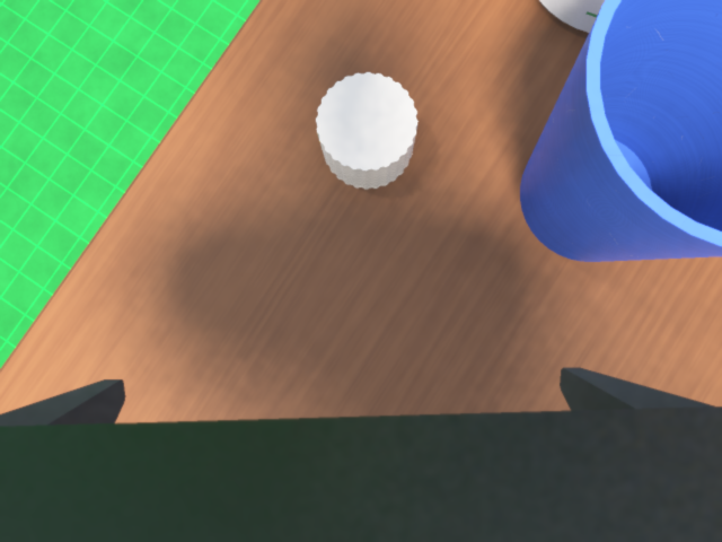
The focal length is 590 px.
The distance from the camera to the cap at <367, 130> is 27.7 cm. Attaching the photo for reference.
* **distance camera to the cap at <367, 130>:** 27.7 cm
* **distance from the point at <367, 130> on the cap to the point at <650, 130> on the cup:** 13.5 cm
